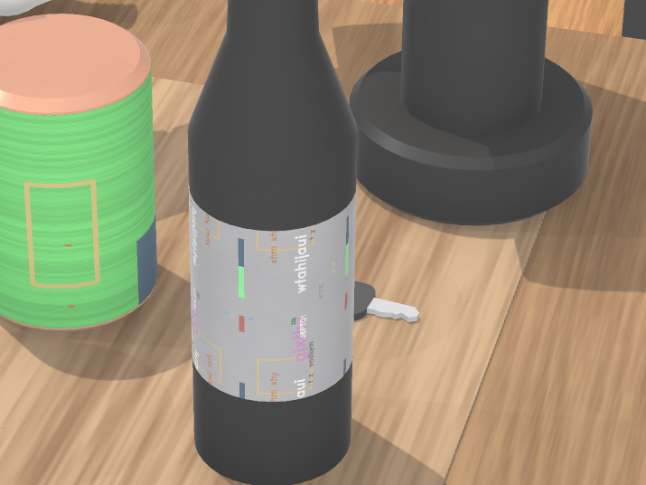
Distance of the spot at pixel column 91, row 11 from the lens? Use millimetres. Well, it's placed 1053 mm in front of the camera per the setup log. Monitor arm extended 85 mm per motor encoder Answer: 1053
